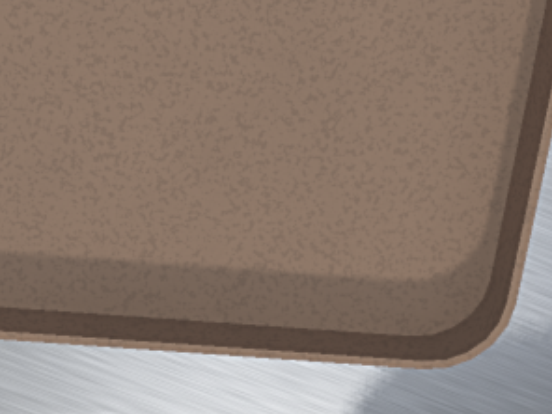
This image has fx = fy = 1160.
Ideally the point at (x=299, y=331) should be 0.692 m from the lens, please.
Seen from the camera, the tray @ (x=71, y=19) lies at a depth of 0.251 m.
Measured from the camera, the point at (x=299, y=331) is 0.285 m away.
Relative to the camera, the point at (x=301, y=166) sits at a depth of 0.271 m.
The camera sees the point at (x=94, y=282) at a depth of 0.275 m.
